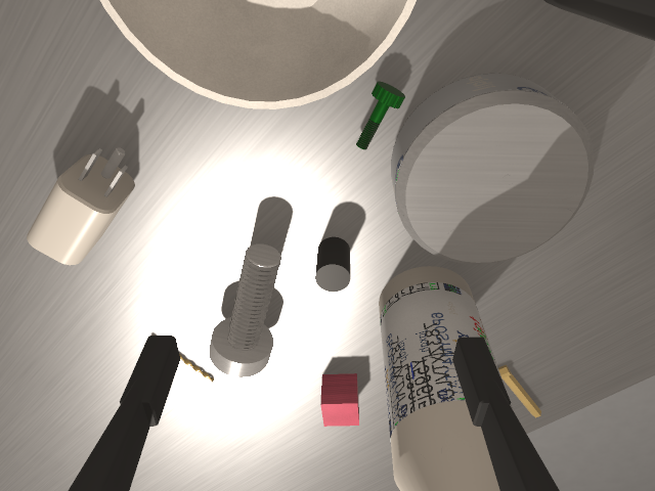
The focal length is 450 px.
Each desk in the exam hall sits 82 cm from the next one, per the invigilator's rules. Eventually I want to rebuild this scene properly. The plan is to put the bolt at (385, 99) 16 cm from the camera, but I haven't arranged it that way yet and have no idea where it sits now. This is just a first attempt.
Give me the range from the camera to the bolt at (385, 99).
I'd estimate 19.6 cm.

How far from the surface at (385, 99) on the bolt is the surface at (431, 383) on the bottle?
My estimate is 12.6 cm.

